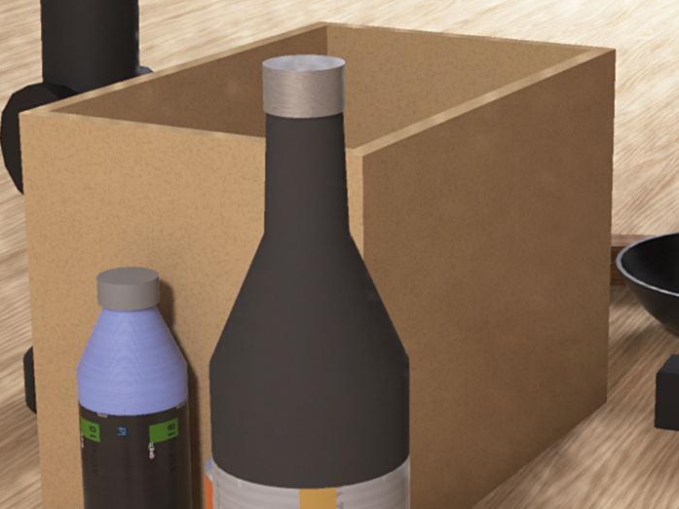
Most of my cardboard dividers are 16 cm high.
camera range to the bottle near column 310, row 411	75 cm.
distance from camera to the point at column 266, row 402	75.2 cm.
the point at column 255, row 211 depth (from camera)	99.5 cm.
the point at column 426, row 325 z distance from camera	103.8 cm.
